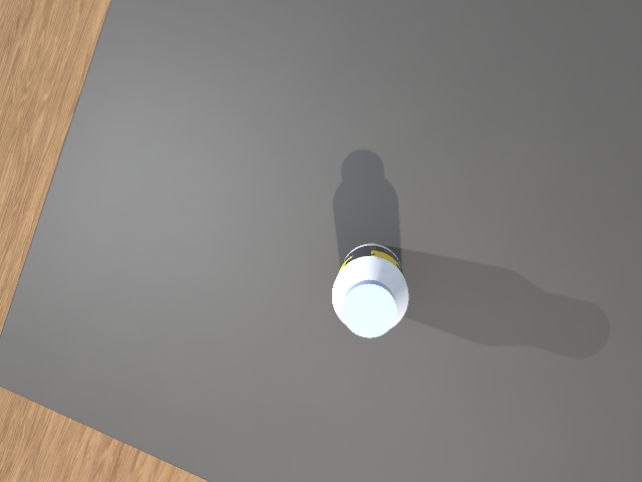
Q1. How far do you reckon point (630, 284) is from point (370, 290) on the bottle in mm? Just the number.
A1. 231

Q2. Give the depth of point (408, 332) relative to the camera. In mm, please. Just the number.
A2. 425

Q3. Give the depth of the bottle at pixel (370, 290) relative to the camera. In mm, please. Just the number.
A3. 295

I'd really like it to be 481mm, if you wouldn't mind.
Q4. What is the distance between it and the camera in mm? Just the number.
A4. 295

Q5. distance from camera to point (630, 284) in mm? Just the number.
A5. 405

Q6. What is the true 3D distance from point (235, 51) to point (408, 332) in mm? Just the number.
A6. 257

